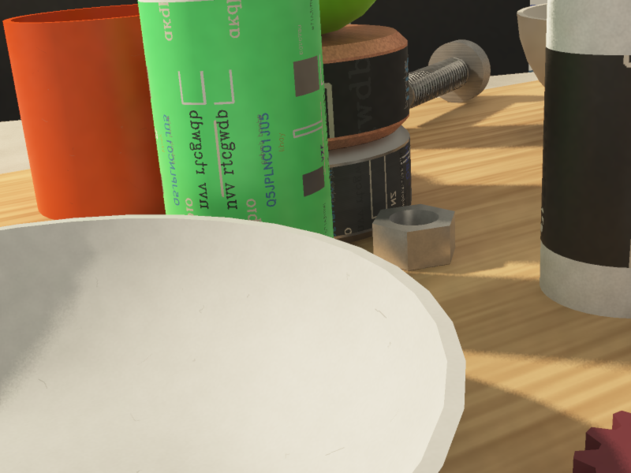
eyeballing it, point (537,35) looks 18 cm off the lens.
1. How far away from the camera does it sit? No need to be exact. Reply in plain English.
Roughly 41 cm.
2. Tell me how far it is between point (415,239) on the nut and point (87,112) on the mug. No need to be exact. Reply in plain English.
I get 14 cm.
